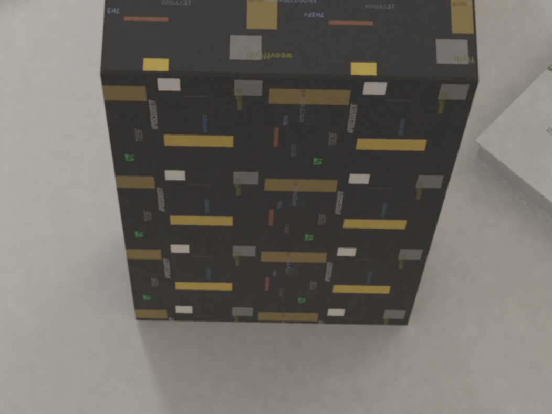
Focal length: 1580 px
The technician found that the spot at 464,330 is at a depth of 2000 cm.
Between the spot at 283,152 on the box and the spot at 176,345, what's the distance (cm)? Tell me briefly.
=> Roughly 13.6 cm.
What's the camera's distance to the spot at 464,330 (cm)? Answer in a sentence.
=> It looks closer to 55.1 cm, so I'd double-check that 2000 cm.
